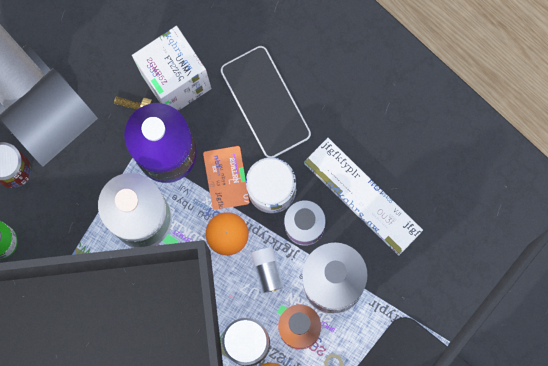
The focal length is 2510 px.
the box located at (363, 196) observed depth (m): 3.61
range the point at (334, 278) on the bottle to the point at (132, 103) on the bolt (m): 0.49
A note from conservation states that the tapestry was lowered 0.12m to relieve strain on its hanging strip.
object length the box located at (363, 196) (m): 0.19
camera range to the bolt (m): 3.63
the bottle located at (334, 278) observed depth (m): 3.32
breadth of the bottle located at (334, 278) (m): 0.09
